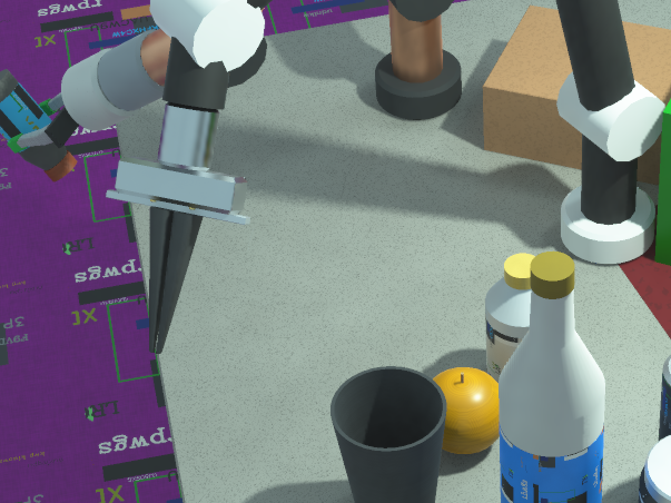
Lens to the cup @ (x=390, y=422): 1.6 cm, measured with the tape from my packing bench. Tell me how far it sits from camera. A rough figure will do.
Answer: Roughly 1.6 meters. The 1.6 cm figure must have the wrong number or unit.
